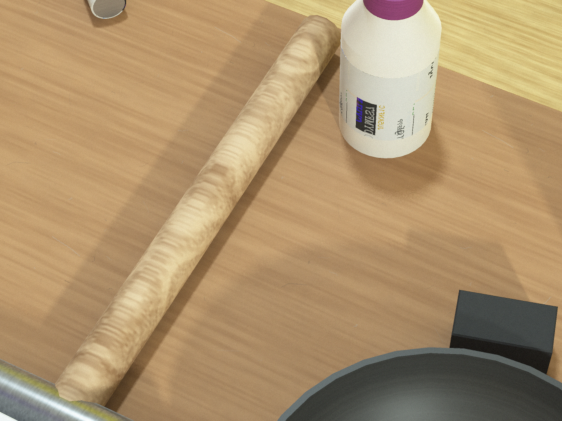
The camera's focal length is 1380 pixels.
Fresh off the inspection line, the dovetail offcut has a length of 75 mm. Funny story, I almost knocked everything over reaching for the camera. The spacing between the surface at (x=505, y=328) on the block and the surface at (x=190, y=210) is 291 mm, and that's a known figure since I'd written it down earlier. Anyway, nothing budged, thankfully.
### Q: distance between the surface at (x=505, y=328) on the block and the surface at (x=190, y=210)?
Based on your figure, 291 mm.

